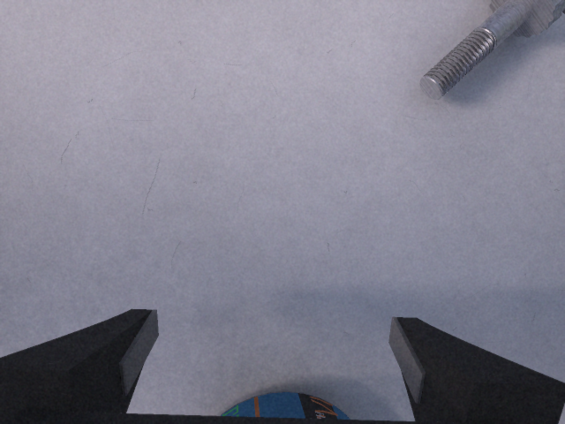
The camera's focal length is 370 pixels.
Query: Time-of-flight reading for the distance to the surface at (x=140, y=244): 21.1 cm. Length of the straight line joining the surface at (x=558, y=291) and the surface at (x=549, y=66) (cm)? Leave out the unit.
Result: 14.6
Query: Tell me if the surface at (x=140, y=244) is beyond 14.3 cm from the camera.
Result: yes
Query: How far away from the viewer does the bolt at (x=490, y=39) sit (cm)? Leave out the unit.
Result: 20.2
